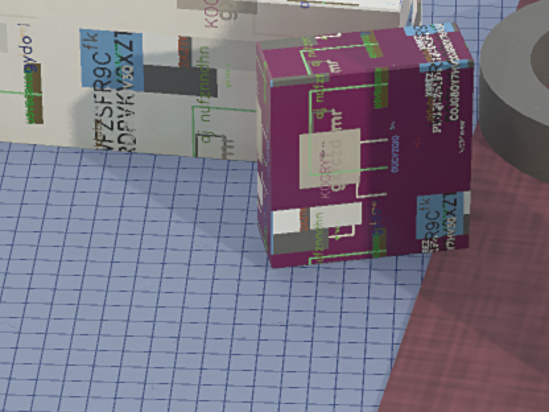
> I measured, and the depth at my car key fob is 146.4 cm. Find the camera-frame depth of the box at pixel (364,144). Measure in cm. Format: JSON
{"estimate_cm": 118.8}
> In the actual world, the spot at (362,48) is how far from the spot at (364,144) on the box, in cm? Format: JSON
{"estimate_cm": 3.3}
